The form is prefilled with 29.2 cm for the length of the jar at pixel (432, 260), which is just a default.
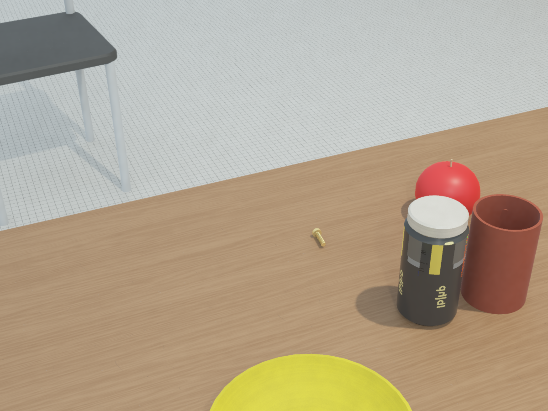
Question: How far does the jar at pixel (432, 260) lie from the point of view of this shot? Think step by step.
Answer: Actual size ≈ 14.2 cm
Endpoints: (425, 325), (440, 196)
Size in the image = √((440 - 425)² + (325 - 196)²) = 130 px
Focal length ≈ 770 px
Depth = focal length · actual size / size in the image = 770 · 14.2 / 130 = 84.1 cm
